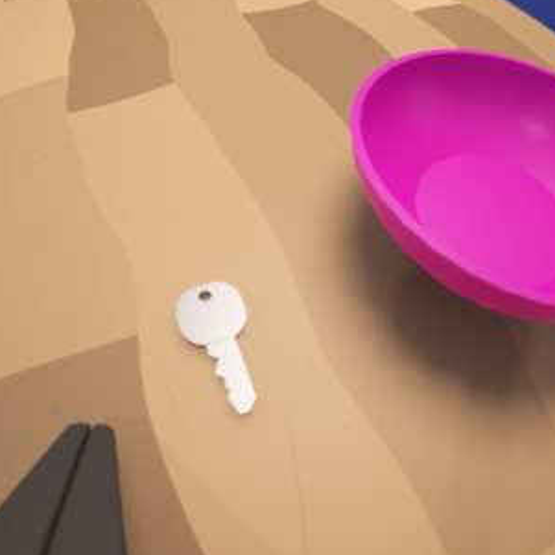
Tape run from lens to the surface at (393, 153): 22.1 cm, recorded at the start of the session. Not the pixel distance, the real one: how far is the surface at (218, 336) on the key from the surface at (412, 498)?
9.6 cm
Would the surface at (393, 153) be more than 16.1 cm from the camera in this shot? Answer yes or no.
Yes
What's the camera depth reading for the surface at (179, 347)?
The camera is 18.4 cm from the surface at (179, 347).
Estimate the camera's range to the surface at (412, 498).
15.1 cm.
